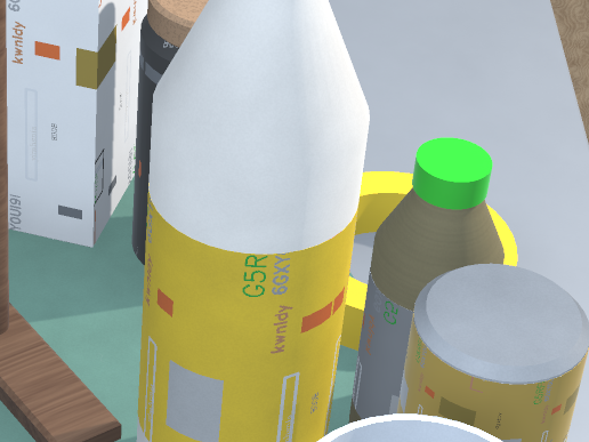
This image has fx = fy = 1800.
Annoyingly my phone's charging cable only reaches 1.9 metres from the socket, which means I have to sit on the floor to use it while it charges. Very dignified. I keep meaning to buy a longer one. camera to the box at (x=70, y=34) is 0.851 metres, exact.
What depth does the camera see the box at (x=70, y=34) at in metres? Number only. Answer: 0.851
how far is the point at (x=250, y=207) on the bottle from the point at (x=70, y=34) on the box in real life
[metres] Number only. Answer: 0.227
